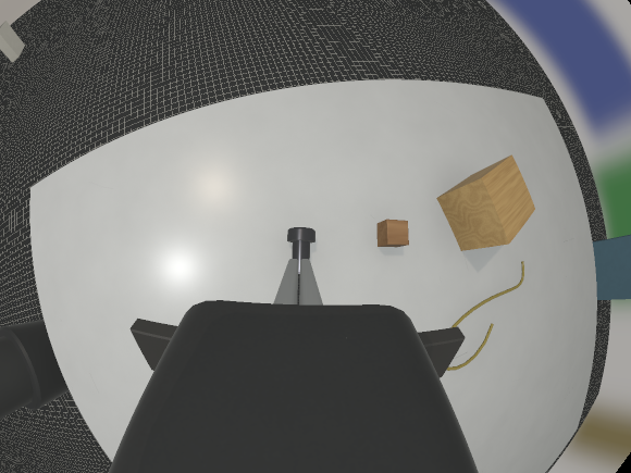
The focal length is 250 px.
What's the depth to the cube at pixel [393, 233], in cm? 16.7cm
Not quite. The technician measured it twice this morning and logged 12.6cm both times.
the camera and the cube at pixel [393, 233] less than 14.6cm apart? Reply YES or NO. YES
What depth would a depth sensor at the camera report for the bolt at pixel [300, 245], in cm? 11.7cm
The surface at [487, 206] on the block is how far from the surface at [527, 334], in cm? 16cm
